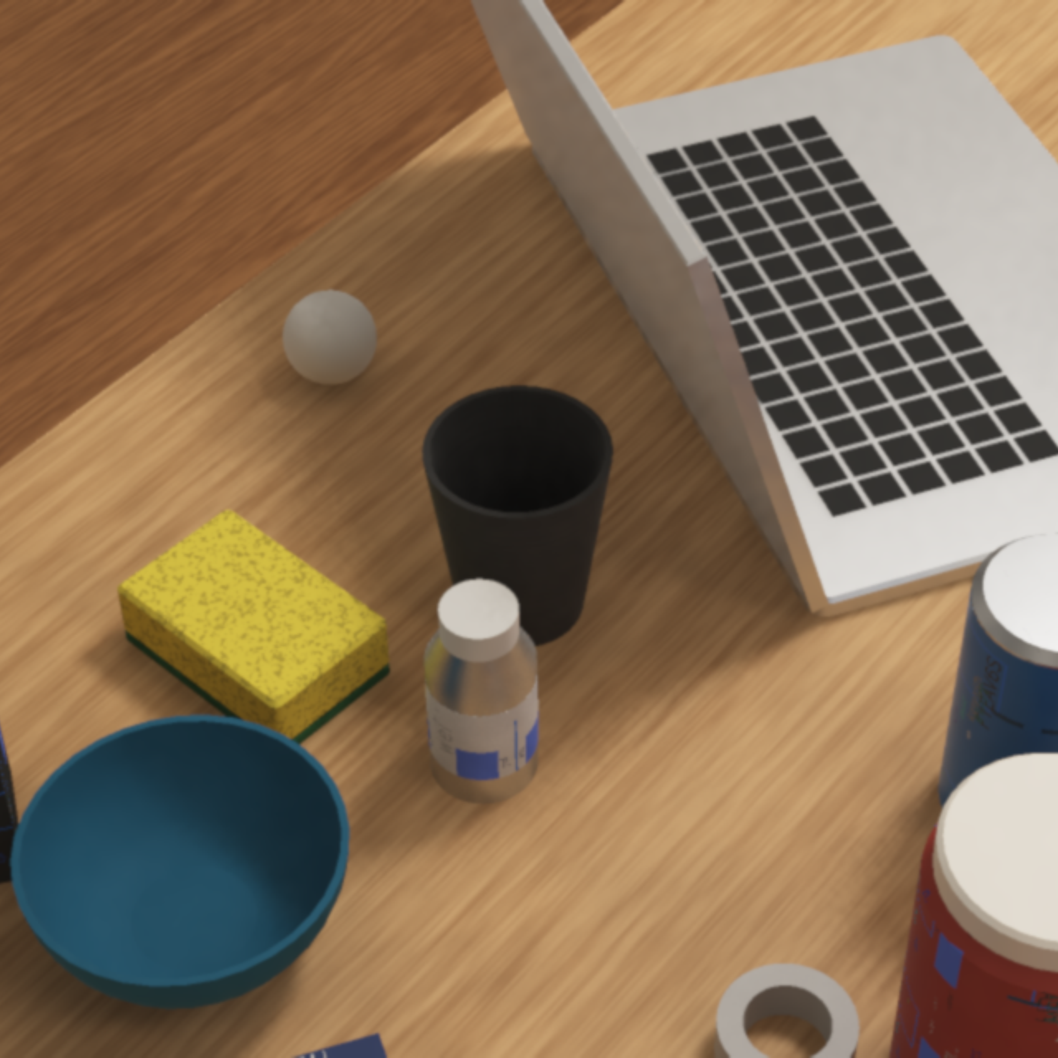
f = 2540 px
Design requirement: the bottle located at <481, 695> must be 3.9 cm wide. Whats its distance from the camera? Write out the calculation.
Real size ~ 4.1 cm
Endpoints: (428, 693), (537, 690)
Size in the image = sqrt((537 - 428)**2 + (693 - 690)**2) = 109 px
Depth = focal length * real size / size in the image = 2540 * 4.1 / 109 = 95.5 cm
